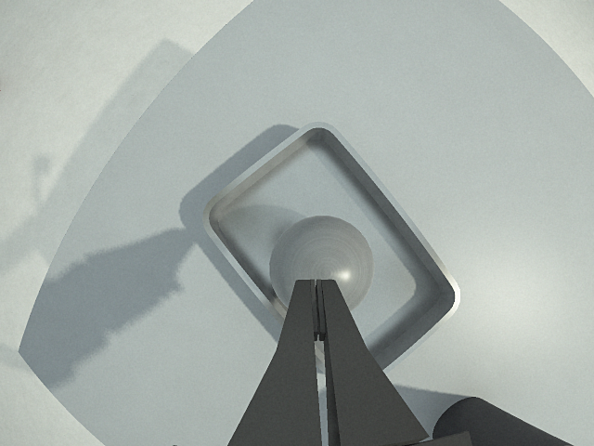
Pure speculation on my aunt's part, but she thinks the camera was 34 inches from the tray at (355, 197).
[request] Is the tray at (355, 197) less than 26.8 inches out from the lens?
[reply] Yes
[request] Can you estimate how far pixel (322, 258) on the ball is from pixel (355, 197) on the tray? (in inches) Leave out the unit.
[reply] 2.9
